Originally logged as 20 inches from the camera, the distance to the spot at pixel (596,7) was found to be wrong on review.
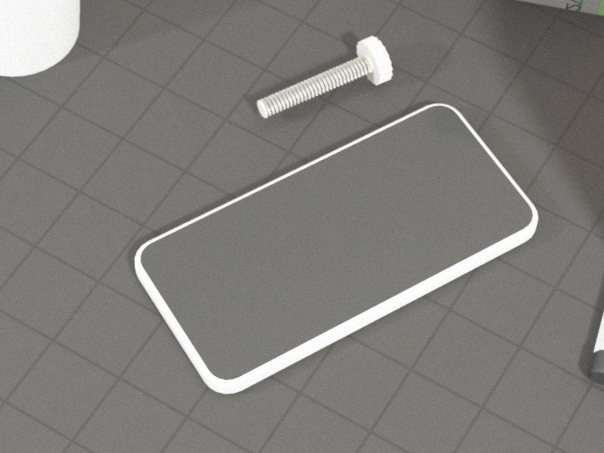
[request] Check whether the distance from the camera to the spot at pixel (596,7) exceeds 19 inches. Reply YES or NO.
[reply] YES.
